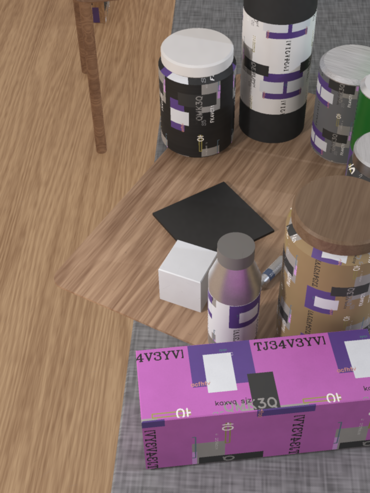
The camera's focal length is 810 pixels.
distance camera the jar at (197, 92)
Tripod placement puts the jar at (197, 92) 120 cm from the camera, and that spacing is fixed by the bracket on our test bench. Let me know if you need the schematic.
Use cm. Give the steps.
Depth: about 120.0 cm (your figure)
So the depth is 120.0 cm.
